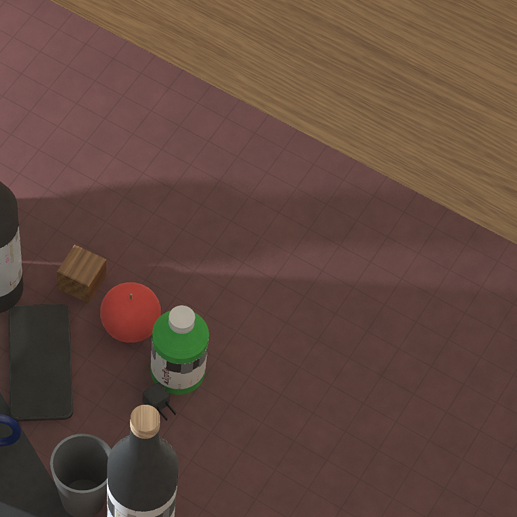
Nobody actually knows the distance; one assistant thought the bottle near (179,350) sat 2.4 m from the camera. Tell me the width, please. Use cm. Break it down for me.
Depth ≈ 209.0 cm
Endpoints: (151, 347), (206, 352)
Span in pixels = √((206 - 151)² + (352 - 347)²) = 55 px
Focal length ≈ 1800 px
Actual span = depth · span in pixels / focal length = 209.0 · 55 / 1800 = 6.4 cm
